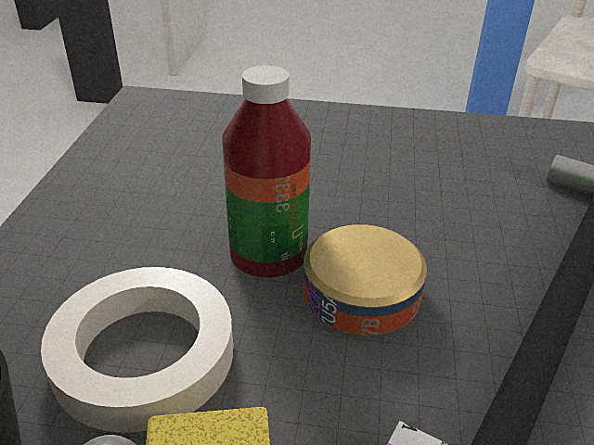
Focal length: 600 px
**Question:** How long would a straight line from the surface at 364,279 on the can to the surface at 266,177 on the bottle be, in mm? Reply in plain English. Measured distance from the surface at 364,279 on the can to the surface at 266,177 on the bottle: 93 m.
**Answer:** 93 m can't be right. It looks like about 93 mm.

